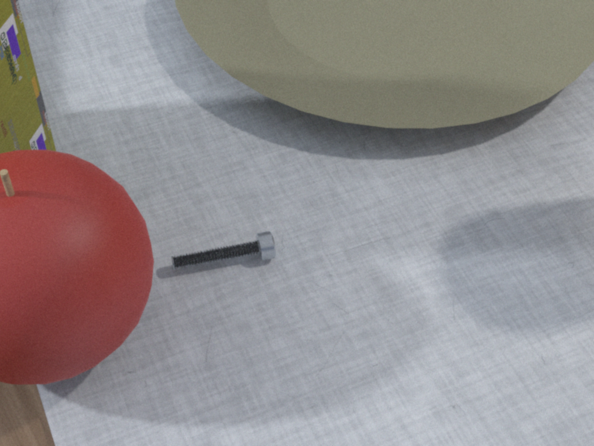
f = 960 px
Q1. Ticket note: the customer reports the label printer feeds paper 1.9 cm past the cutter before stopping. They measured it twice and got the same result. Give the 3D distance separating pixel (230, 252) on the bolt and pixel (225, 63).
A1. ~10.3 cm.

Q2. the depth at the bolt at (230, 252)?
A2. ~38.5 cm.

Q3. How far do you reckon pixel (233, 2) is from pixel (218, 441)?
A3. ~23.7 cm.

